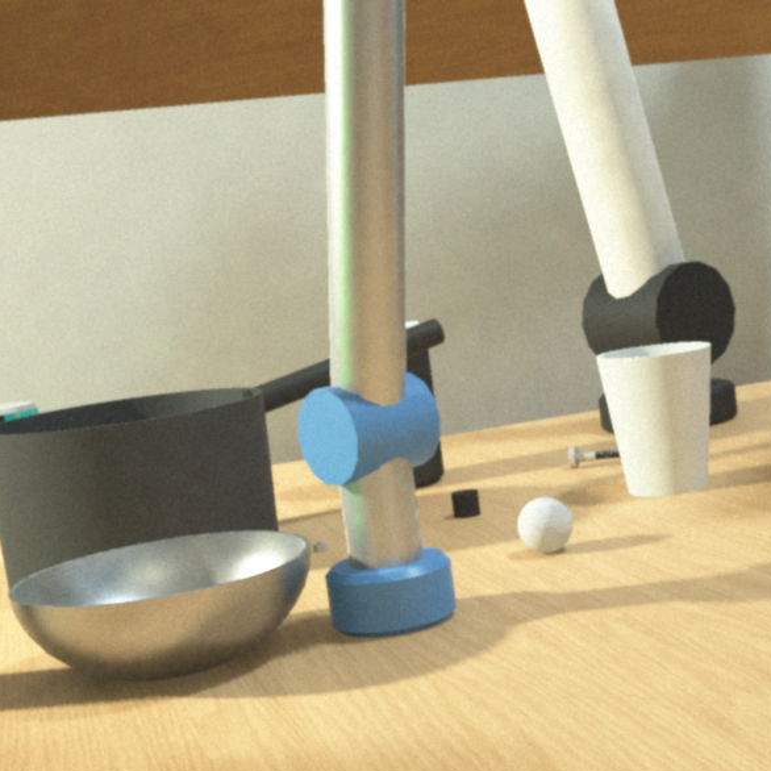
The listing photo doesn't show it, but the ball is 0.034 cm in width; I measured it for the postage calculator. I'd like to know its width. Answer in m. I think there's been a mix-up: it looks like 0.034m, not 0.034 cm.
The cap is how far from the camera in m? Looks like 1.114m.
